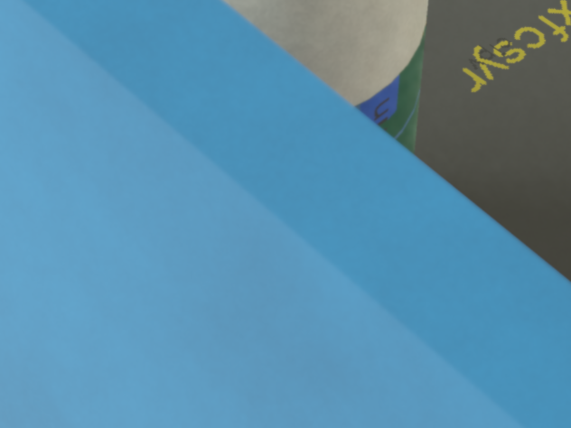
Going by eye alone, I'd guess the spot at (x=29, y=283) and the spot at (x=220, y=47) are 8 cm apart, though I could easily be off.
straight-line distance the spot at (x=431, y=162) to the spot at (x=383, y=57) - 11 cm
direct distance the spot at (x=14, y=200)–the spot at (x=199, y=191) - 5 cm
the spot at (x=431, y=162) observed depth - 69 cm
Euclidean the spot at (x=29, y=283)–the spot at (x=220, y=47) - 6 cm
